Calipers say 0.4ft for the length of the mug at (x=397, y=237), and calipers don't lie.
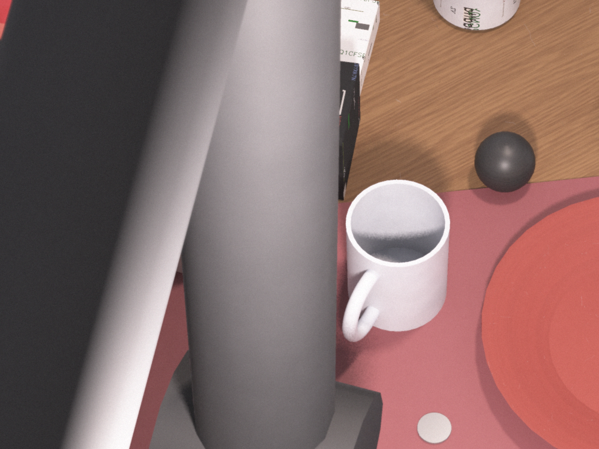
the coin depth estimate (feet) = 5.1
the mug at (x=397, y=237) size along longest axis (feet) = 0.4
